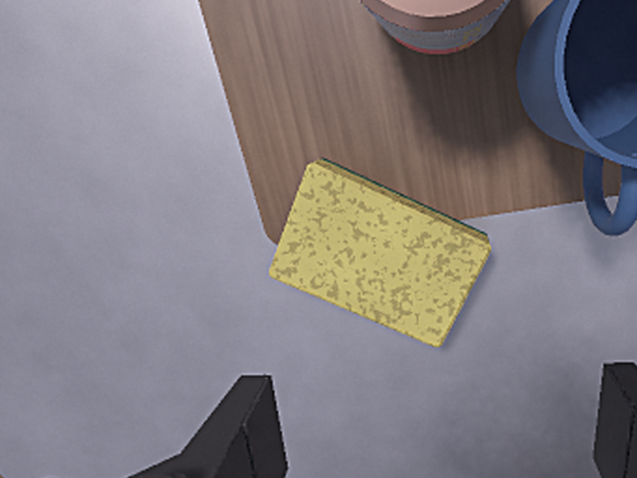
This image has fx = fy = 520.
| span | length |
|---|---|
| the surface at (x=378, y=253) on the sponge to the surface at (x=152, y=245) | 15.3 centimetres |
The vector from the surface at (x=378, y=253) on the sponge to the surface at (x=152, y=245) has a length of 15.3 centimetres.
